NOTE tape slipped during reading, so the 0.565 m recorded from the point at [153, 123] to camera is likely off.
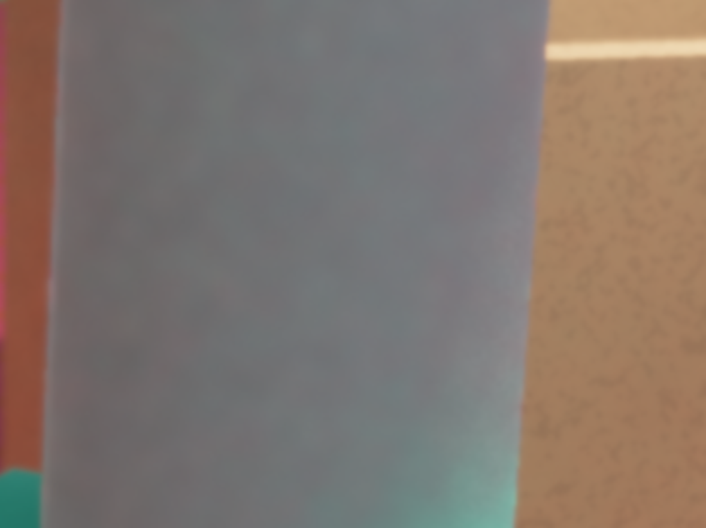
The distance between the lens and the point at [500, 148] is 0.503 m.
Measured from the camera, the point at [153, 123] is 0.493 m away.
